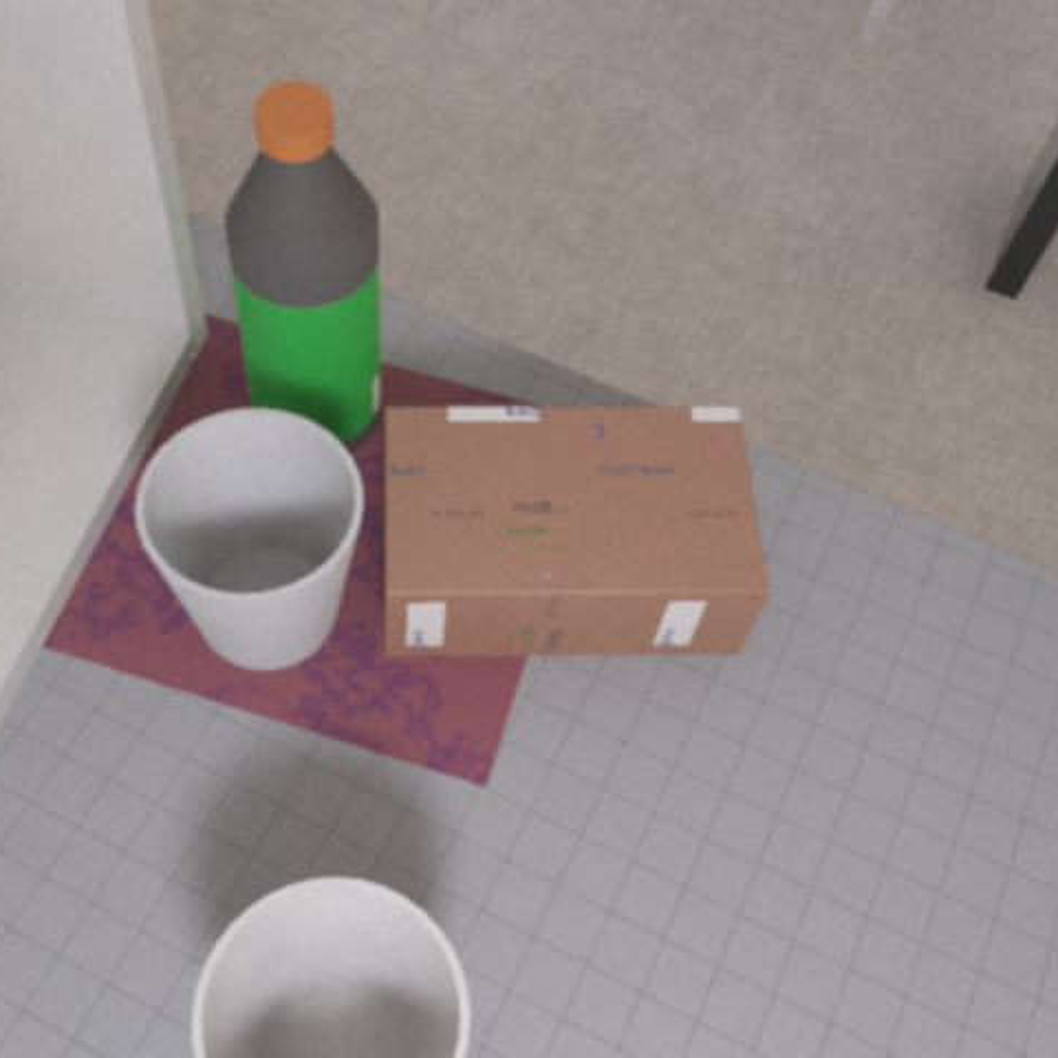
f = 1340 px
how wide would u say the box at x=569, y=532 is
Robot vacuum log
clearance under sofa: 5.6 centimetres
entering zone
11 centimetres
